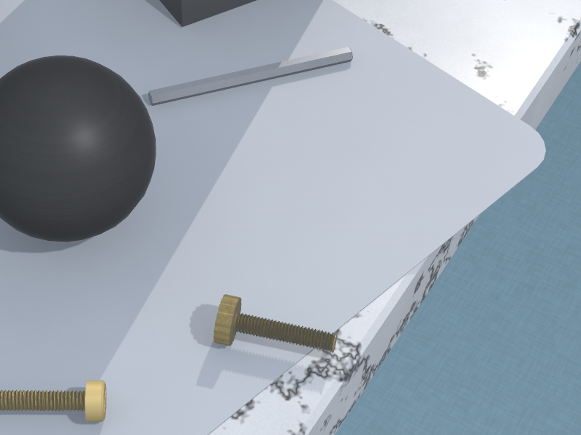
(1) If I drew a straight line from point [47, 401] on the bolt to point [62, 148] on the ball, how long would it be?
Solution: roughly 2.8 inches
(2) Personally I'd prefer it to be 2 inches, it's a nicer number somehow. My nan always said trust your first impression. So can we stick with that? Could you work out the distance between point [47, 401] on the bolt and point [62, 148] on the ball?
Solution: roughly 2.8 inches
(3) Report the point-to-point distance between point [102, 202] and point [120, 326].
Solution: roughly 1.5 inches
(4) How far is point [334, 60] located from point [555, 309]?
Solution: roughly 43.7 inches
